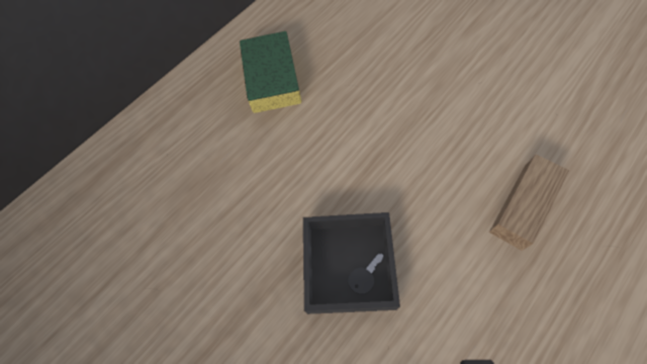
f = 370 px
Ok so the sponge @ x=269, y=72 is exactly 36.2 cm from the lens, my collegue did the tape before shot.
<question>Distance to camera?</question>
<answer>36.2 cm from the camera.</answer>
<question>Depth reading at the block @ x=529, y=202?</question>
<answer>That's 29.2 cm.</answer>
